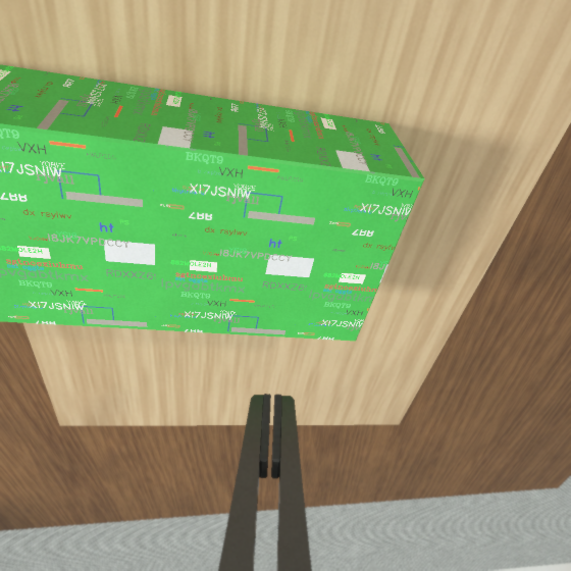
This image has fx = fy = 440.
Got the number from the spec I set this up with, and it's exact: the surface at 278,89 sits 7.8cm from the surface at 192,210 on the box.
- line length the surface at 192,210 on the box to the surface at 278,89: 7.8cm.
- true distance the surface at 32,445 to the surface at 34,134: 35.1cm.
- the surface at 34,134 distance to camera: 15.8cm.
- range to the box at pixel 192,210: 18.5cm.
